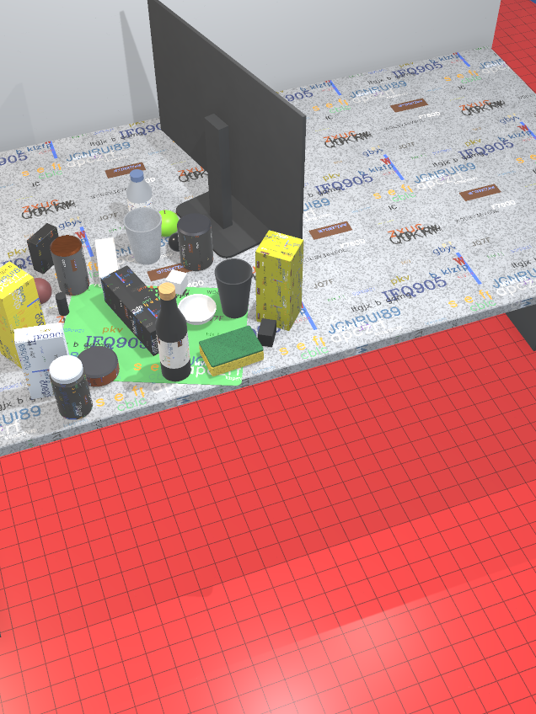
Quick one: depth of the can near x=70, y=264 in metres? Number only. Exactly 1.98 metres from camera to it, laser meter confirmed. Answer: 1.98
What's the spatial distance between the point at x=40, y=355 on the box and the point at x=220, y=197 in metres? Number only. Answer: 0.59
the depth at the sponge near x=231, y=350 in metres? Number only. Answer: 1.9
